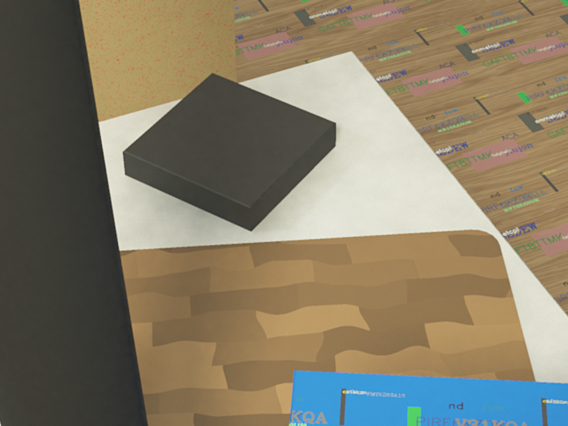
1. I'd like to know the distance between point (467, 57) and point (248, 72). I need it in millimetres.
369 millimetres
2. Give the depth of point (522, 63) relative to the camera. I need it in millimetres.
That's 2596 millimetres.
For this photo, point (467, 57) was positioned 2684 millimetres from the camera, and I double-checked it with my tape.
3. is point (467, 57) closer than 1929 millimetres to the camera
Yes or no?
no
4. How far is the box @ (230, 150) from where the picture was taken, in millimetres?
1038 millimetres.
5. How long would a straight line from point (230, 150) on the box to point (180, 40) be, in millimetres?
Straight line: 407 millimetres.
